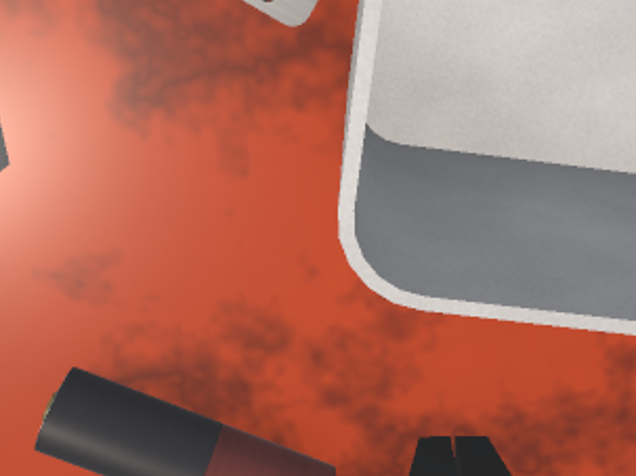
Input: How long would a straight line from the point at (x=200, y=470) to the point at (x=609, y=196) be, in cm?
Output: The distance is about 11.3 centimetres.
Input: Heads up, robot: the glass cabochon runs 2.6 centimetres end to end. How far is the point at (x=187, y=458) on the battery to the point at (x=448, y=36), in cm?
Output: They're about 11.5 centimetres apart.
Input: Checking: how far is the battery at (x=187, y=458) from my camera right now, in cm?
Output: The depth is 21.2 centimetres.
